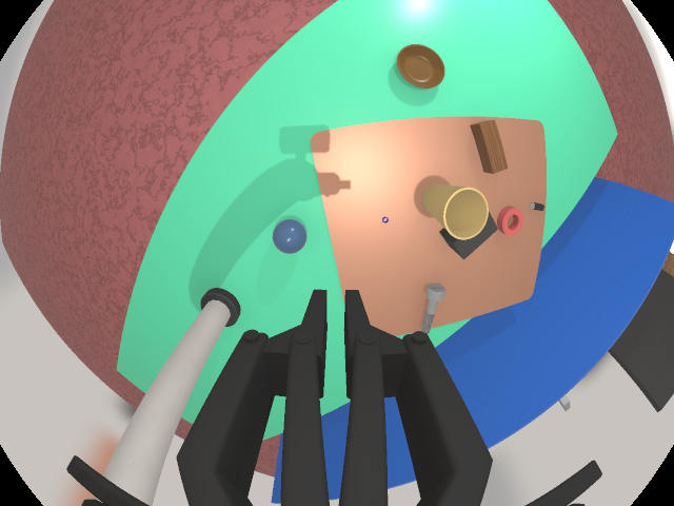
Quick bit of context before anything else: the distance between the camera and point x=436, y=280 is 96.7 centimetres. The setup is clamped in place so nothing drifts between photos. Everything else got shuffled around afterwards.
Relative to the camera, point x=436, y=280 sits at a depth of 96.7 centimetres.
